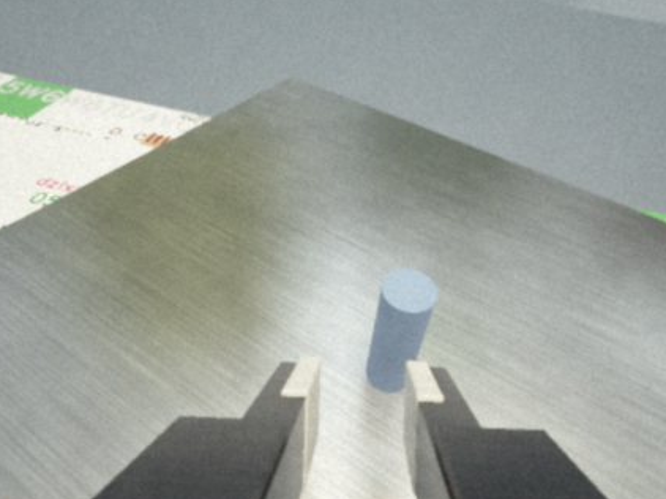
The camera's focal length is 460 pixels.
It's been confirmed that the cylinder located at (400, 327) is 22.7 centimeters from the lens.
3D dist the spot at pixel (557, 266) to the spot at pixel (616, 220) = 9.9 centimeters
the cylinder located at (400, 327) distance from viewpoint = 22.7 centimeters
